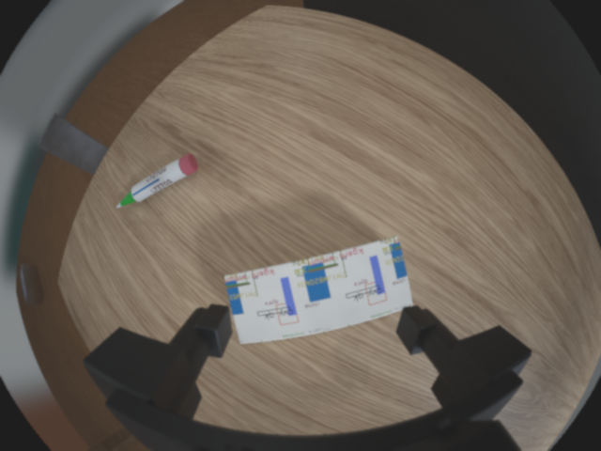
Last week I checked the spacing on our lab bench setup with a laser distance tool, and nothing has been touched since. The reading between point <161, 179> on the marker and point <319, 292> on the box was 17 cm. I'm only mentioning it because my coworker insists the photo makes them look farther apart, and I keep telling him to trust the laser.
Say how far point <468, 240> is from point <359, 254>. 11.8 cm
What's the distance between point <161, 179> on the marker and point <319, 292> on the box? 17 cm
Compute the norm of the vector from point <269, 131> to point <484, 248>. 23.1 cm
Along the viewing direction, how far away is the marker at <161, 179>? 16.4 cm
